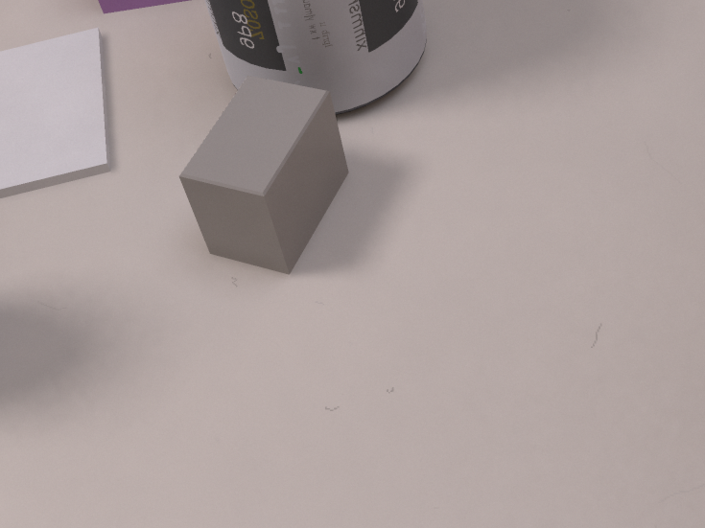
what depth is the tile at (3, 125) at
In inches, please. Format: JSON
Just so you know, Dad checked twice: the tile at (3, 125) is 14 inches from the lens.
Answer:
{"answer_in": 14}
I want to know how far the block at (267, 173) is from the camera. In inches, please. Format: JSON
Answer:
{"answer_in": 11.2}
